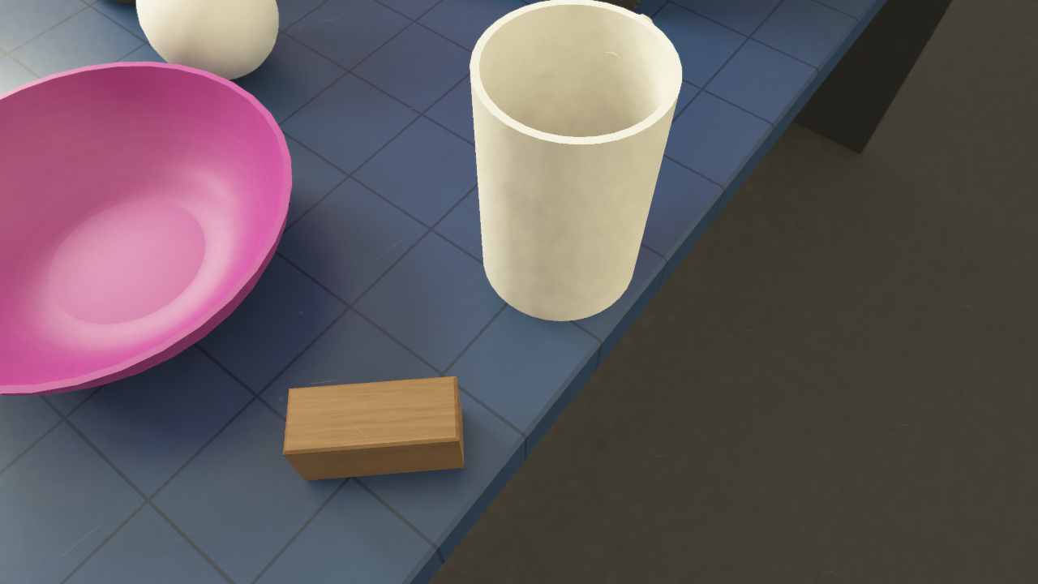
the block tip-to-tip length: 6.1 cm.
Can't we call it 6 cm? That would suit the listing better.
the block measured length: 6.1 cm.
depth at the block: 25 cm.
